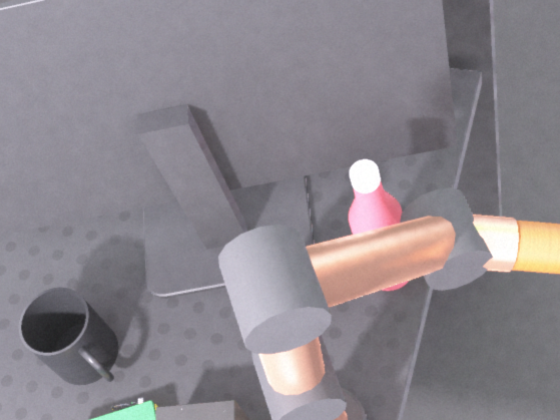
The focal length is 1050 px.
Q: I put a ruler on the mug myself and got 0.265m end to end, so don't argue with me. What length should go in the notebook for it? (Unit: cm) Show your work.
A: Real size ≈ 26.5 cm (given)
Answer: 26.5 cm
